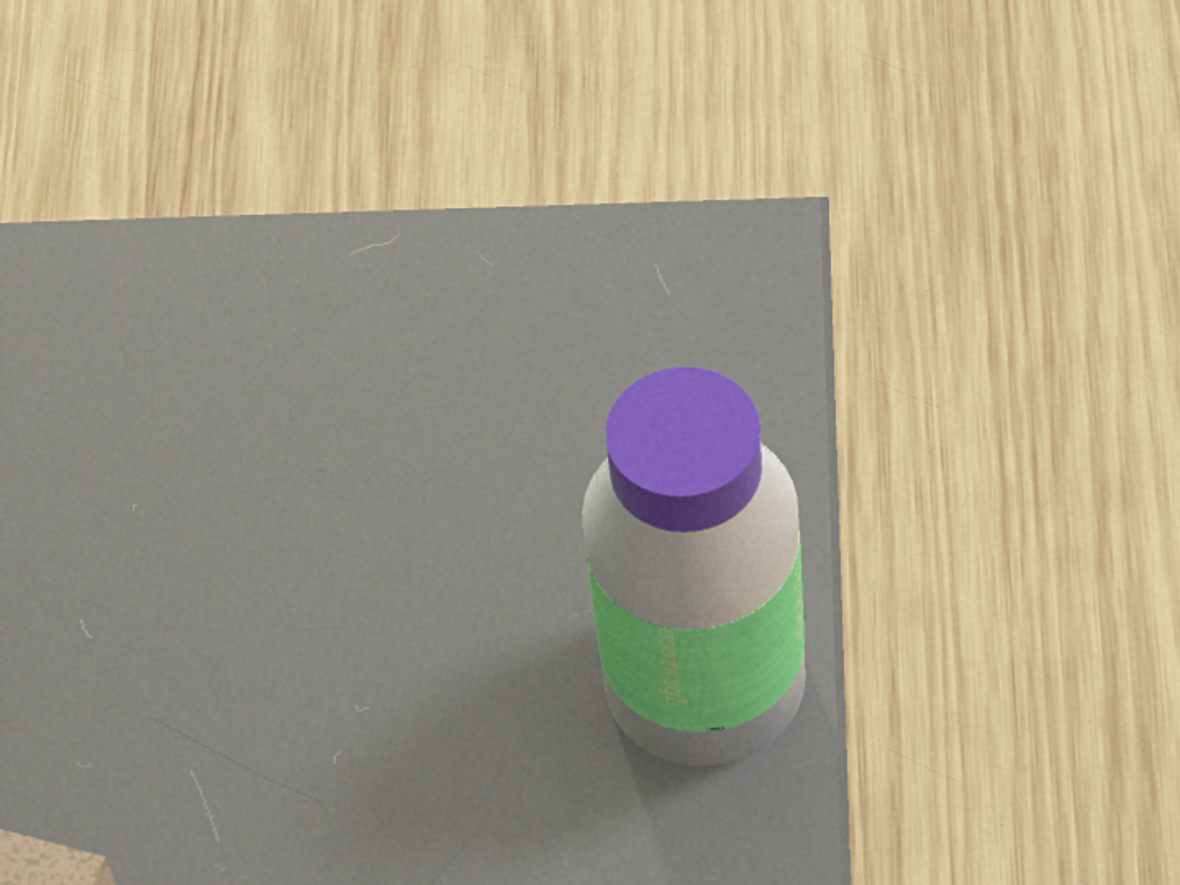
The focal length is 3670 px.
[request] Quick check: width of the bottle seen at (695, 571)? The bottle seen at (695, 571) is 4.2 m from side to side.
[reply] Roughly 4.2 centimetres. The 4.2 m figure must have the wrong number or unit.
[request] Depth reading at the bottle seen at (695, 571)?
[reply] ~71.7 centimetres
